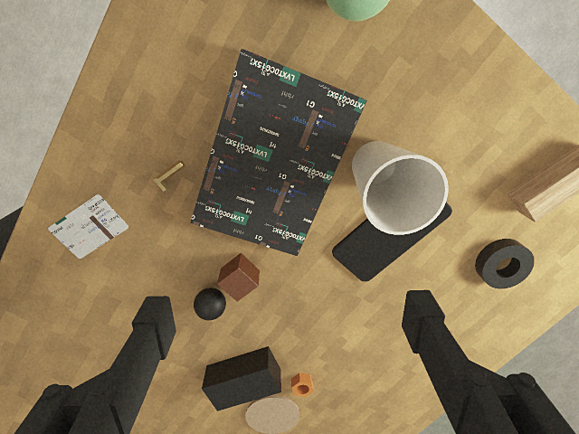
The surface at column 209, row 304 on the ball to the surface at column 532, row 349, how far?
181 centimetres.

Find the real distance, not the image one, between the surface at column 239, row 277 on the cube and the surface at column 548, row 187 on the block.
38 centimetres.

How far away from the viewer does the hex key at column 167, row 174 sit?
40.6 centimetres.

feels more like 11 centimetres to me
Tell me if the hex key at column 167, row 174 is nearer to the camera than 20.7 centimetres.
No.

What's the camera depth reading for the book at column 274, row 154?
38.3 centimetres.

